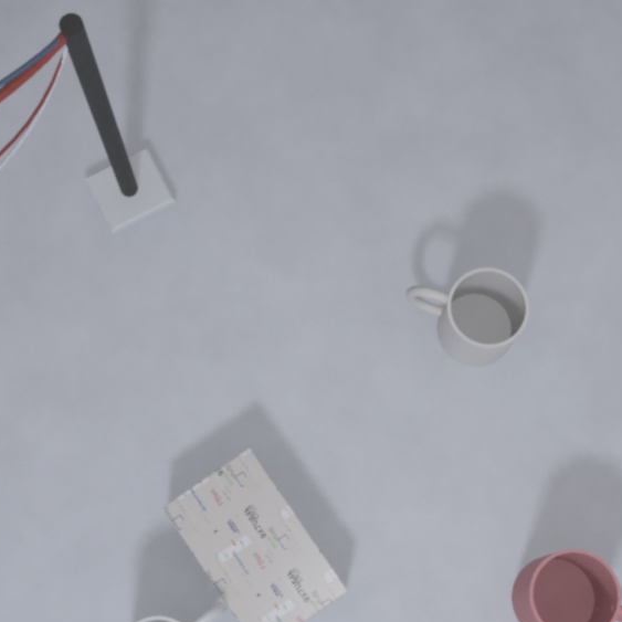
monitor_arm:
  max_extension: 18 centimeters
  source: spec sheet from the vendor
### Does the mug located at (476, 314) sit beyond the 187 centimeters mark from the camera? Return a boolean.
False

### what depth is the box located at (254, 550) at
The box located at (254, 550) sits about 135 centimeters away.

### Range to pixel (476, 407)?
Depth: 144 centimeters.

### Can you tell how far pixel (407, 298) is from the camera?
Estimated at 141 centimeters.

